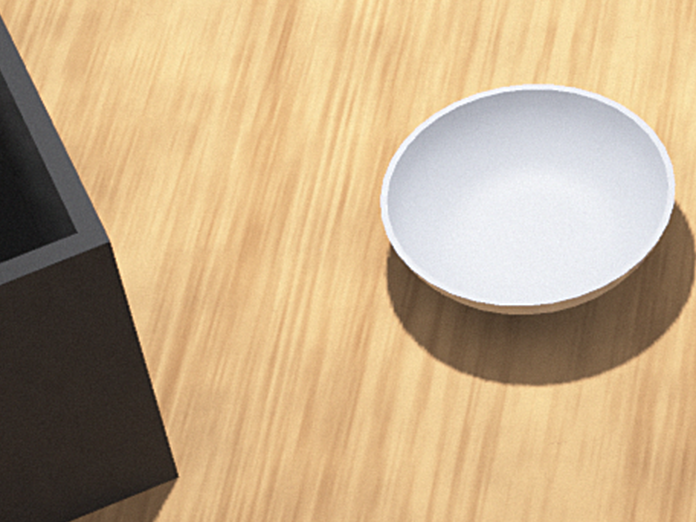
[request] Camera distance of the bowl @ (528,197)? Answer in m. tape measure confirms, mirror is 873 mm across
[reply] about 1.314m
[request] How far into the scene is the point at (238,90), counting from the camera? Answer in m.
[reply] about 1.389m
